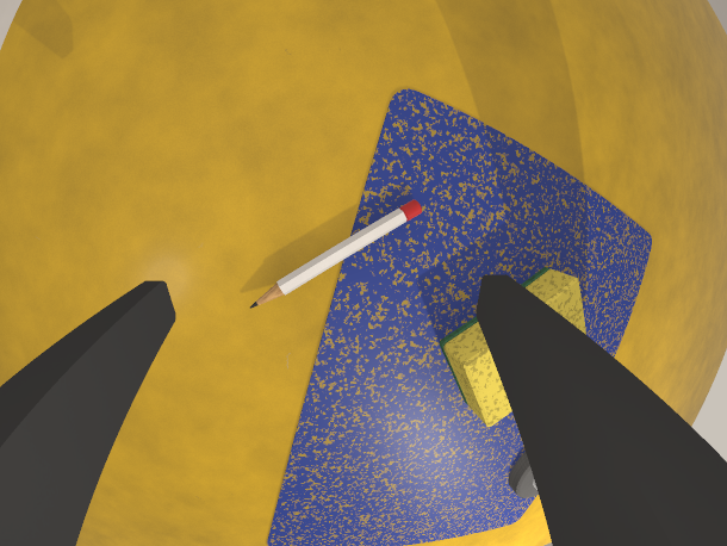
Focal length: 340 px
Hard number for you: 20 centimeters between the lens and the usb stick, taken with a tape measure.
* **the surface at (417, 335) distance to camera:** 23 centimeters.
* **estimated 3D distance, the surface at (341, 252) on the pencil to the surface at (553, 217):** 18 centimeters.
